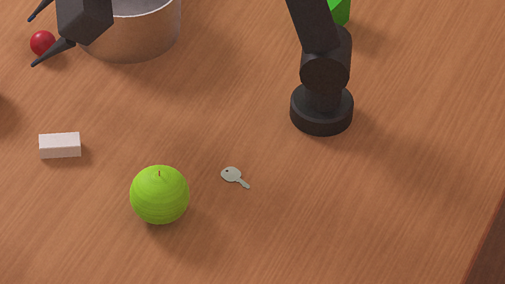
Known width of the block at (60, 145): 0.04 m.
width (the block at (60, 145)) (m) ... 0.04
